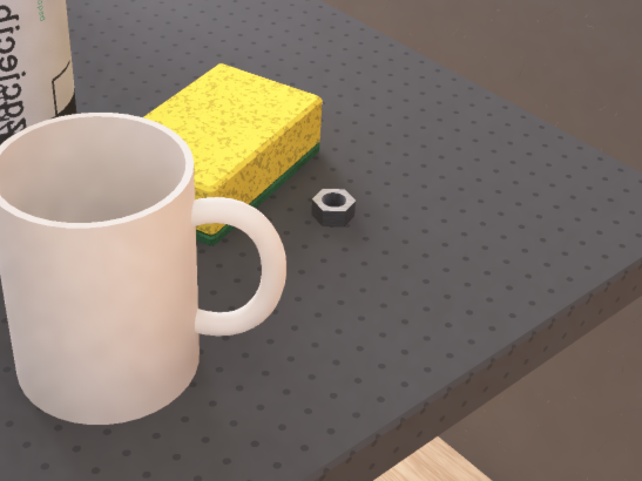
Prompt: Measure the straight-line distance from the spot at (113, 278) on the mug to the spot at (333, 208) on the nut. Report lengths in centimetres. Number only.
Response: 17.5

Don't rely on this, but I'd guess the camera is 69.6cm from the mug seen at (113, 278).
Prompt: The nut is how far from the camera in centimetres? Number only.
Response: 55.3

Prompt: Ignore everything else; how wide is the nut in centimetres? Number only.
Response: 2.1

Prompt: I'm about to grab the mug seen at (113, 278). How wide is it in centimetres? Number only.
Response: 10.7

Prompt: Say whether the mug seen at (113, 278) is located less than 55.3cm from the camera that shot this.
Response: yes

